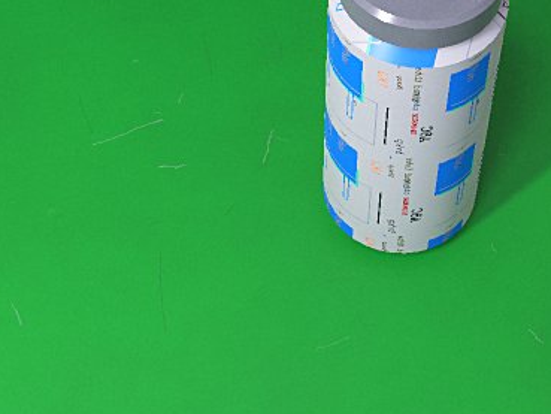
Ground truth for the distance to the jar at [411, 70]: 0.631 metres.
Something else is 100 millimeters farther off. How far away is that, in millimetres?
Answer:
731 millimeters
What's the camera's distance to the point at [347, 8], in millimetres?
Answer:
Around 630 millimeters
